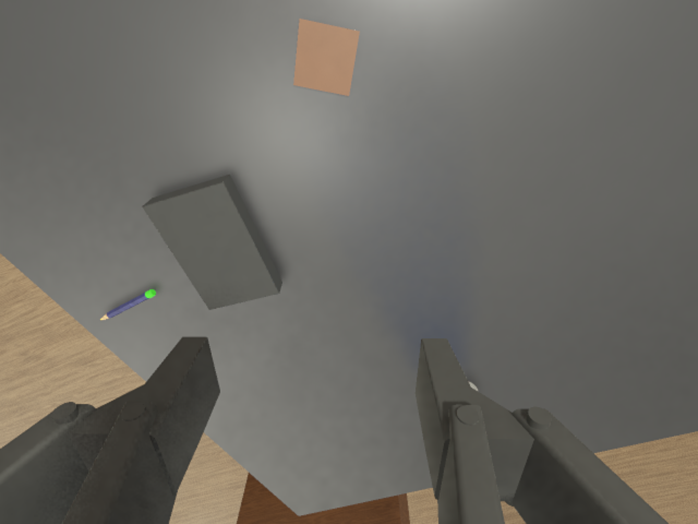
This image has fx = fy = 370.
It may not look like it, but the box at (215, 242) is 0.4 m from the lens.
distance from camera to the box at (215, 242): 0.4 m
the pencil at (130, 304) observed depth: 0.468 m
